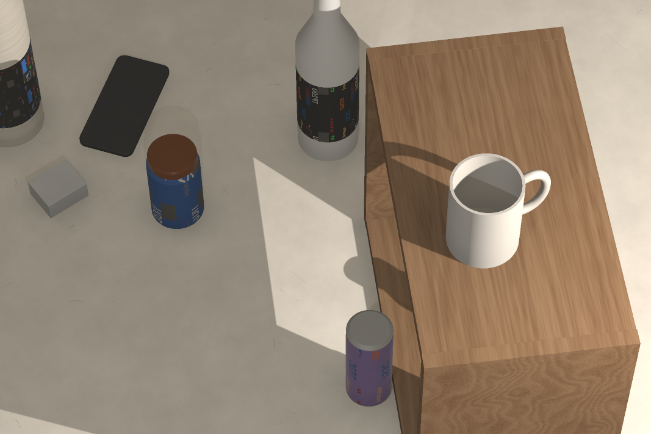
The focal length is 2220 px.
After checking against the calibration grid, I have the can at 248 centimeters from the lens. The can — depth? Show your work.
Depth = 248.0 cm, as given
Answer: 248.0 cm
